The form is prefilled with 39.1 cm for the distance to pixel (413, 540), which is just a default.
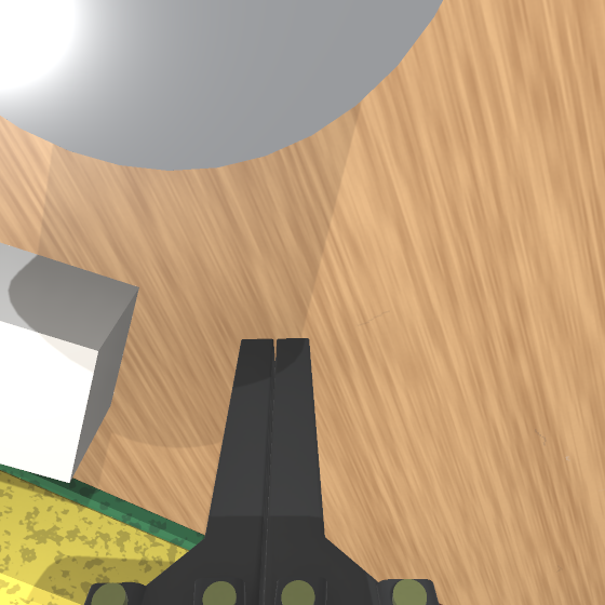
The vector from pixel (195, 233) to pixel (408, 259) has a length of 4.6 cm.
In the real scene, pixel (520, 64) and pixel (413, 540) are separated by 12.6 cm, point to point.
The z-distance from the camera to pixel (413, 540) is 17 cm.
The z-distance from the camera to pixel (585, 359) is 14 cm.
